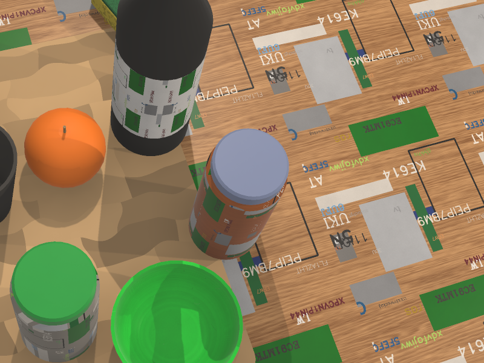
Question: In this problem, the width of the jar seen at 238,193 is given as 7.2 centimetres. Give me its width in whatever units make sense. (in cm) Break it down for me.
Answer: Actual span ≈ 7.2 cm (your figure)
So the width is 7.2 cm.
